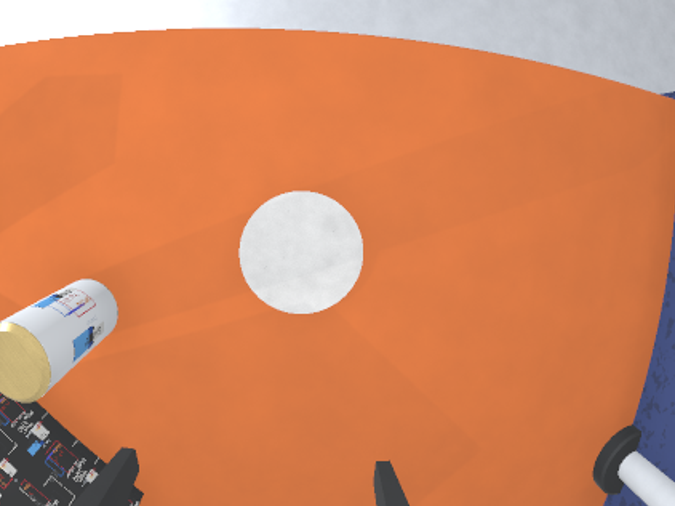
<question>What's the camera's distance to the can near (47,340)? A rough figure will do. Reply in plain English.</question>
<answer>Maybe 23 cm.</answer>
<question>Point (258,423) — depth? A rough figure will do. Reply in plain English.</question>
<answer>It's 38 cm away.</answer>
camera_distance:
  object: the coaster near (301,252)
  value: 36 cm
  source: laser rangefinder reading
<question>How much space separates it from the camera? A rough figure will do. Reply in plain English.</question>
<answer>36 cm from the camera.</answer>
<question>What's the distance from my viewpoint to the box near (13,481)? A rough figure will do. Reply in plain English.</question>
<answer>27 cm.</answer>
